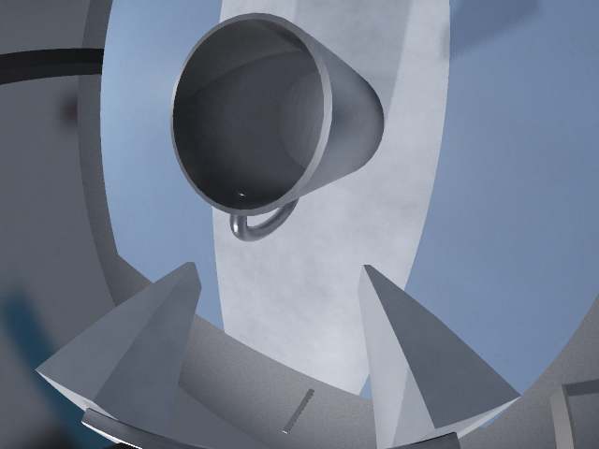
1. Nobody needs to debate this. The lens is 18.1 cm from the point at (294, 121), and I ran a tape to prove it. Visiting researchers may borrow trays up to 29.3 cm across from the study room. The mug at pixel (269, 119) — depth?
~17.5 cm
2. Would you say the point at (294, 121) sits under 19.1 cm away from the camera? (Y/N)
Y
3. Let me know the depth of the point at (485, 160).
~13 cm
